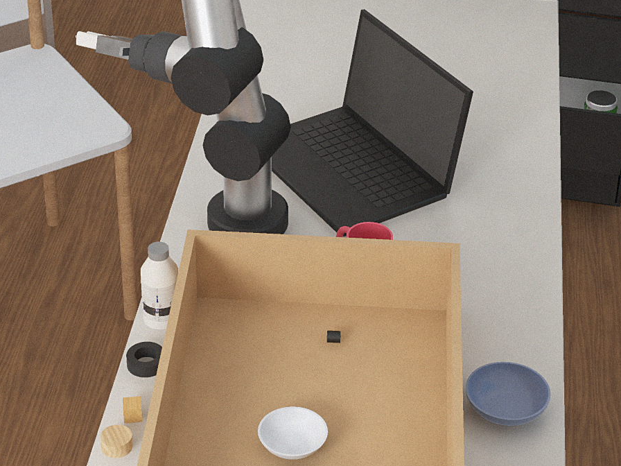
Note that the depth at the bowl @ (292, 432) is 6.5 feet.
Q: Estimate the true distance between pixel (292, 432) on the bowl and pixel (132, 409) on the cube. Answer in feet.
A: 0.7
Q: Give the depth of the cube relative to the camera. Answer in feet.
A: 6.5
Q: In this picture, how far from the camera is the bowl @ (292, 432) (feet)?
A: 6.5
